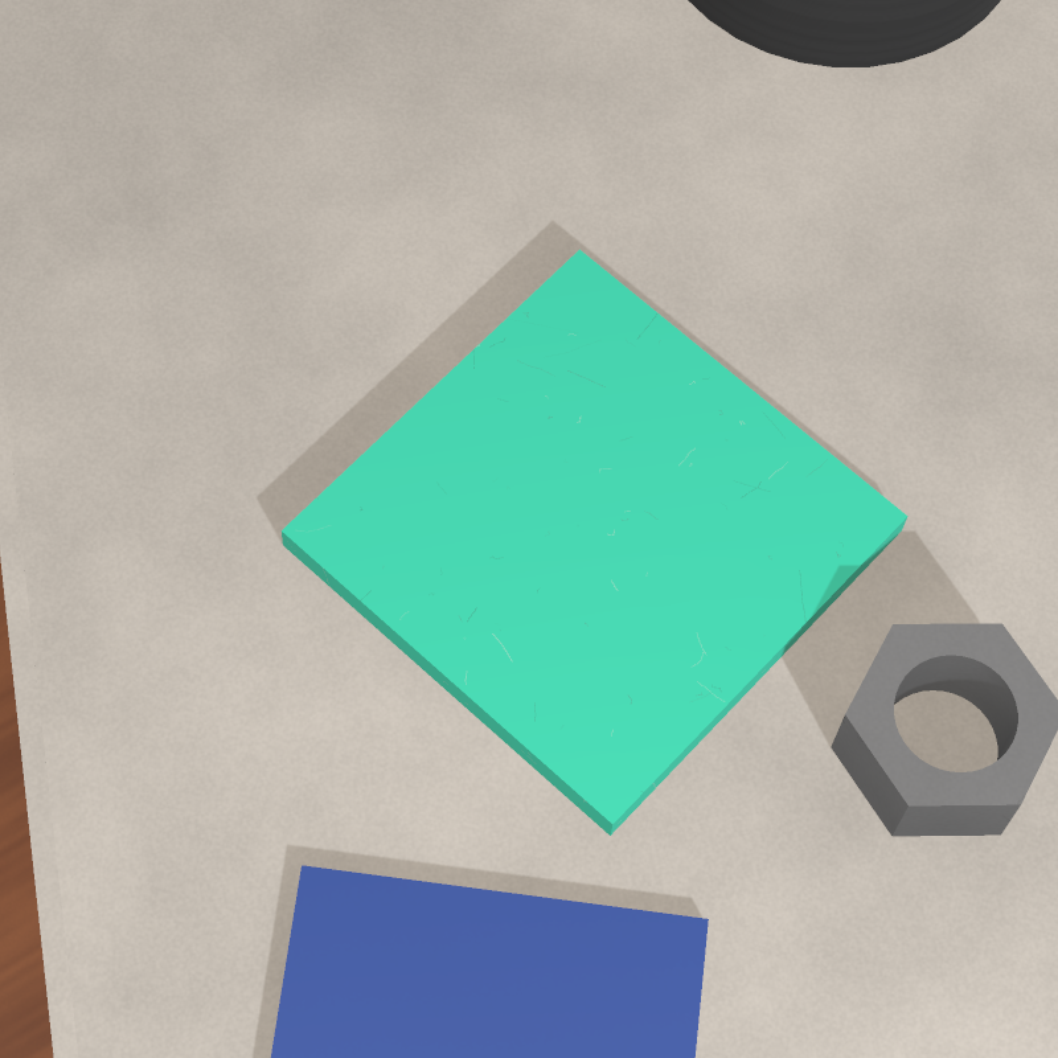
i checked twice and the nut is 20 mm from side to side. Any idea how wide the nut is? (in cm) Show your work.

Real size ≈ 2.0 cm (as stated)
There's nothing to calculate: the width is 2.0 cm.
